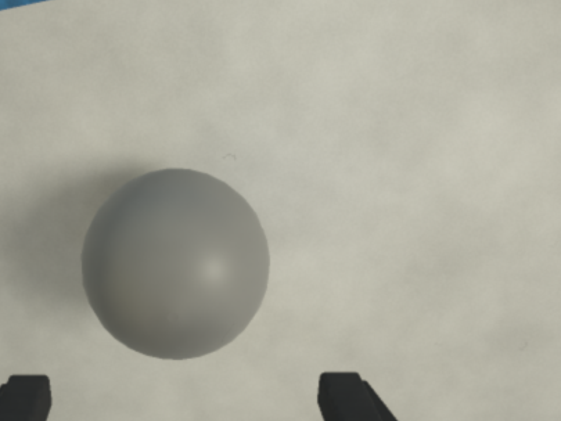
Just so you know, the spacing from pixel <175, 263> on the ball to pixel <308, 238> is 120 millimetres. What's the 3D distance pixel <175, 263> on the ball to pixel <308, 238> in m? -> 0.12 m.
